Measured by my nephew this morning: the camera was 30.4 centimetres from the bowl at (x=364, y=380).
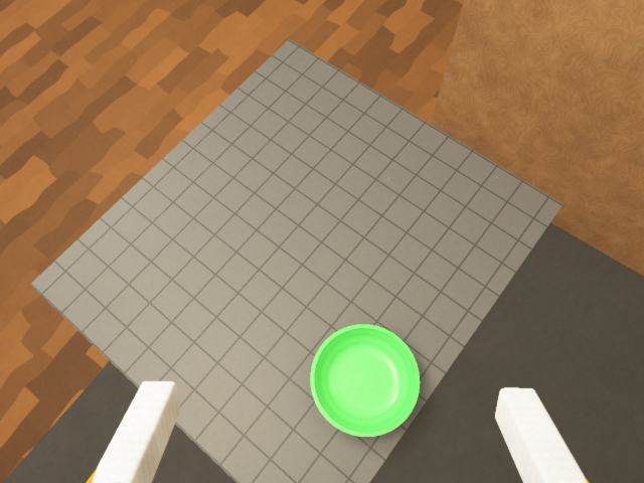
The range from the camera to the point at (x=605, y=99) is 53.3 centimetres.
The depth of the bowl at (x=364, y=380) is 30.4 centimetres.
